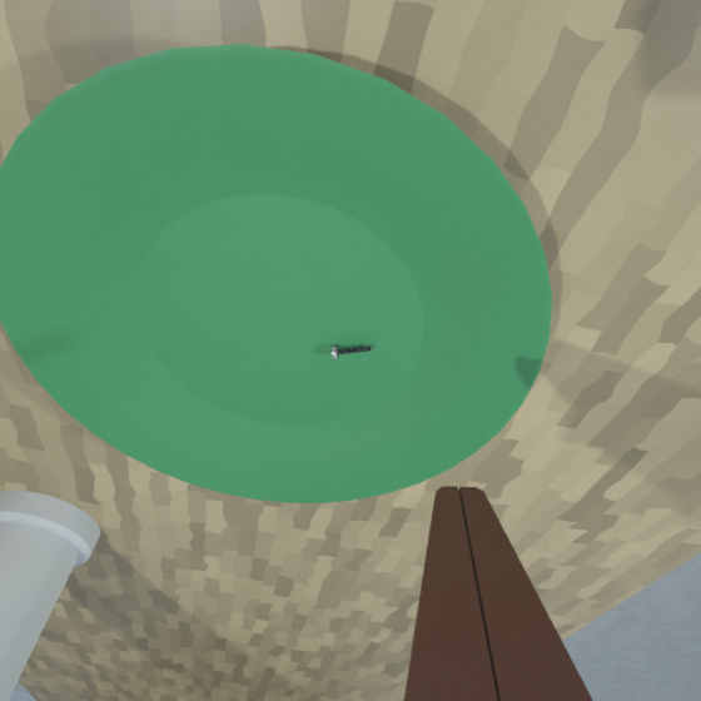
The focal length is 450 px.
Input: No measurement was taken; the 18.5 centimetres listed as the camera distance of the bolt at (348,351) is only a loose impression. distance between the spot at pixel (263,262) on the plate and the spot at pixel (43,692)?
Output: 93.2 centimetres.
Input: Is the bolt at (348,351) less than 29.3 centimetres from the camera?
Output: Yep.
